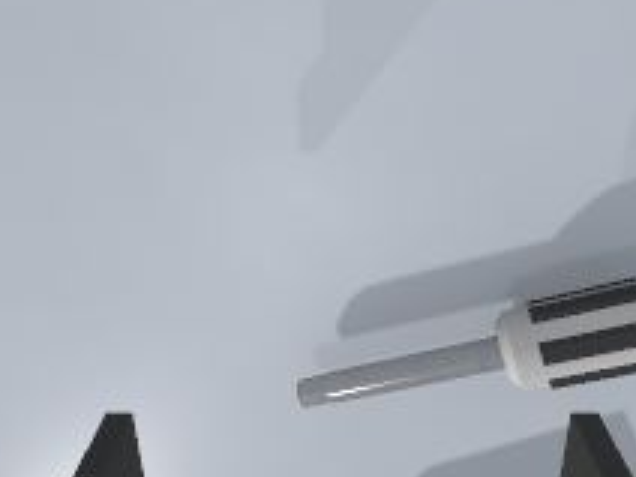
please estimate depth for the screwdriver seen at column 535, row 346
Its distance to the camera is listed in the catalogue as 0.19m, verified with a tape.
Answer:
0.19m
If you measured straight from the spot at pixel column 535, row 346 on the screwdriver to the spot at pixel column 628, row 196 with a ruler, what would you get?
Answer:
0.06m
